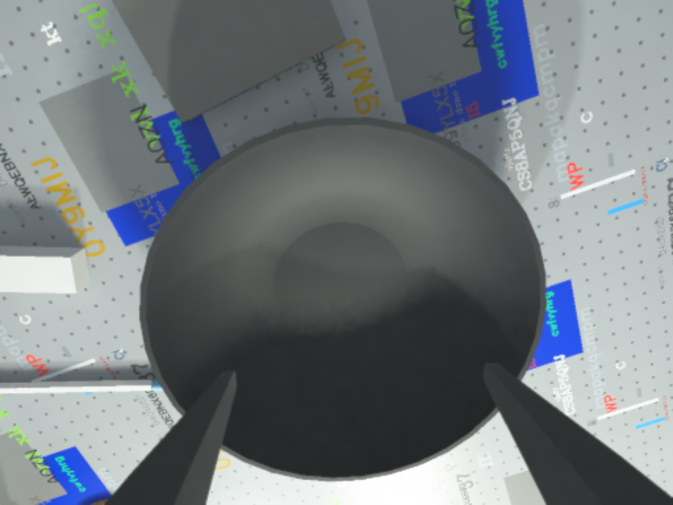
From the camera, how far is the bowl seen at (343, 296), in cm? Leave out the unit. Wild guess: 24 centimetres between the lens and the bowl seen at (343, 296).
24.9
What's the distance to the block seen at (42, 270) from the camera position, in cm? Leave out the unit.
22.1
